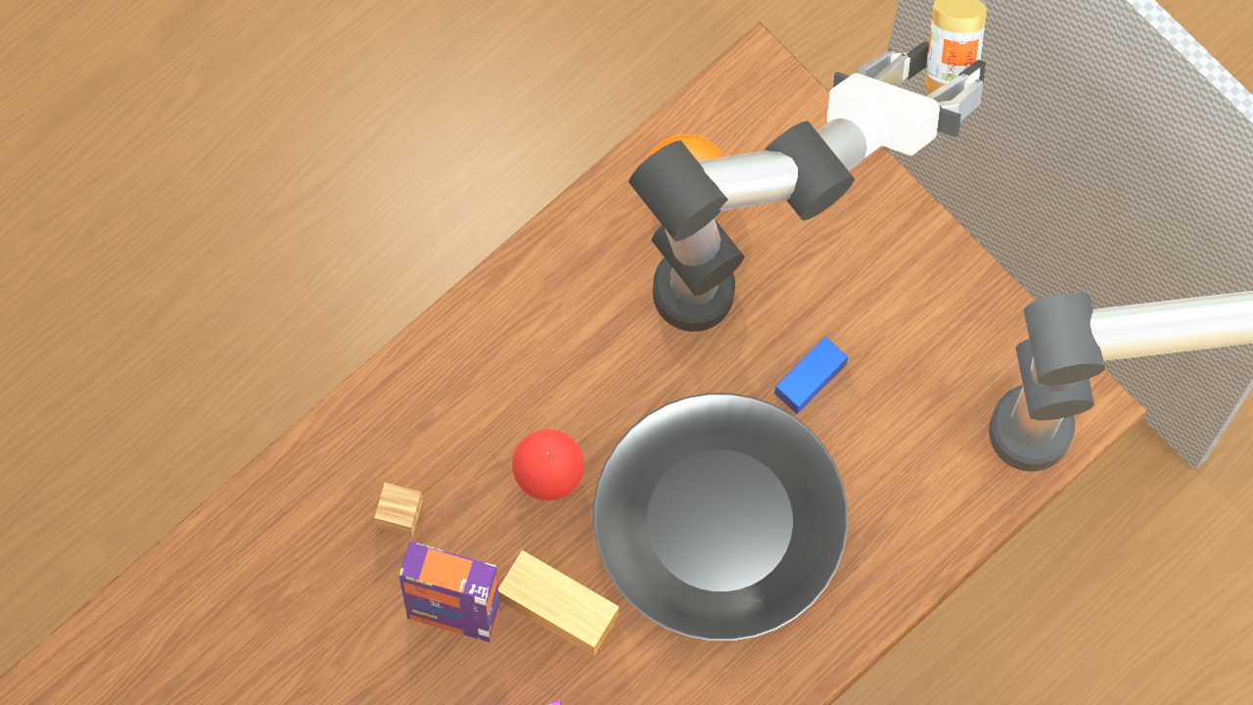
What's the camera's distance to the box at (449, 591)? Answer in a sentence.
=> Seen from the camera, the box at (449, 591) lies at a depth of 3.27 m.
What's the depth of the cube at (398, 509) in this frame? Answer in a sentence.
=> The distance from the camera to the cube at (398, 509) is 3.43 m.
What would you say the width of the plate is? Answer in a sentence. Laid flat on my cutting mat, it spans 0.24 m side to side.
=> Edge to edge, the plate spans 0.24 m.
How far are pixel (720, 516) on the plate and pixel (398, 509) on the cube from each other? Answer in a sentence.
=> The segment joining pixel (720, 516) on the plate and pixel (398, 509) on the cube has a length of 0.31 m.
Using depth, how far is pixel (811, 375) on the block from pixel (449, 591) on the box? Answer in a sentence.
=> From pixel (811, 375) on the block to pixel (449, 591) on the box it is 0.44 m.
